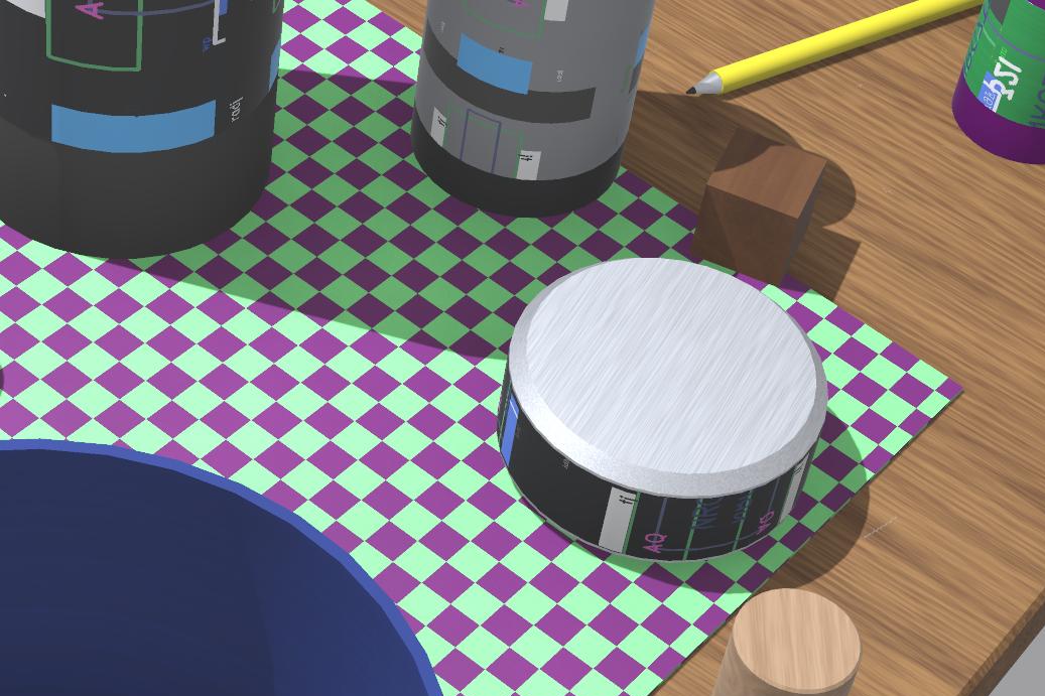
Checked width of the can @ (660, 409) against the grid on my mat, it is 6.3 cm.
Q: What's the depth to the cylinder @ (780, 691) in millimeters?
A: about 474 mm
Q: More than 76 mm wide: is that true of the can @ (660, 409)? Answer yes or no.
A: no
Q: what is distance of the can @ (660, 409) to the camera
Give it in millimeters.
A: about 521 mm
